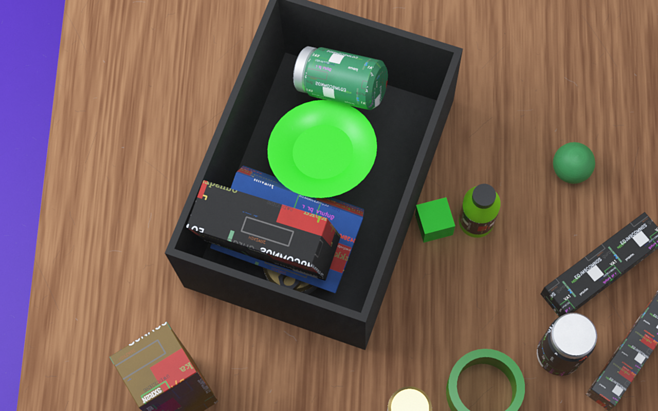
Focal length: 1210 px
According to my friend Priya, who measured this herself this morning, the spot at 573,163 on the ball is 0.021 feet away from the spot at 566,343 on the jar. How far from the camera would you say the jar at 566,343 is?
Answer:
Roughly 4.8 feet
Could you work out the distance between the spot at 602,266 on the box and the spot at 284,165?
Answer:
Roughly 1.4 feet
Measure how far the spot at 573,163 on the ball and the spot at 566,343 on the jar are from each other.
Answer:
That 0.021 feet doesn't fit this picture. I'd estimate 0.9 feet.
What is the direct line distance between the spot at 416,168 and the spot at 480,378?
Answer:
Roughly 1 foot
